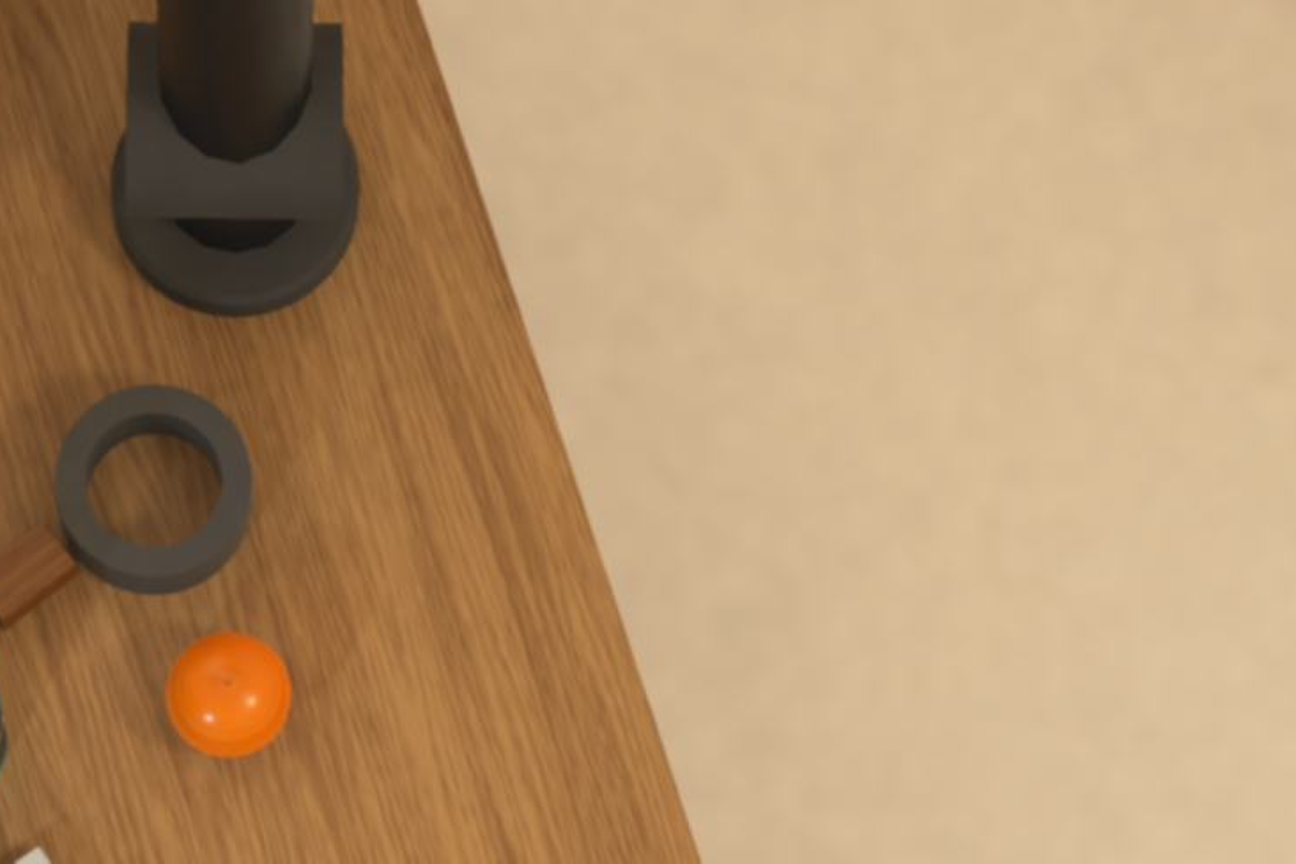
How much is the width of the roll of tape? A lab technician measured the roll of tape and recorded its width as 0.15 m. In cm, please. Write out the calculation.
Real size ≈ 15.0 cm (as stated)
No estimate is needed, so the answer is 15.0 cm.
